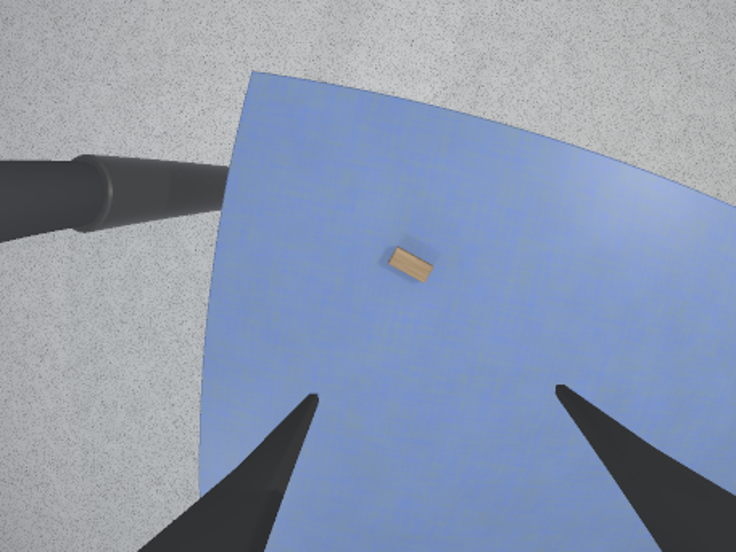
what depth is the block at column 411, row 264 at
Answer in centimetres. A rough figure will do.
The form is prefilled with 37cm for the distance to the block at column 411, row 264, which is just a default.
44cm
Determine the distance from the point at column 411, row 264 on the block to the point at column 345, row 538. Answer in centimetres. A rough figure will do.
38cm
